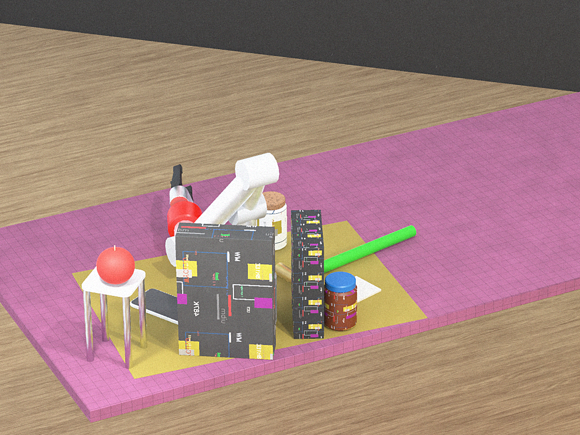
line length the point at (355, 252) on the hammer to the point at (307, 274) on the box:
0.35 metres
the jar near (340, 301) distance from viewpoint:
4.64 metres
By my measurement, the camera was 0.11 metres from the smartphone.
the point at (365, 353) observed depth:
6.25 metres
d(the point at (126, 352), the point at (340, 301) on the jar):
0.44 metres
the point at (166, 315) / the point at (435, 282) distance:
0.58 metres
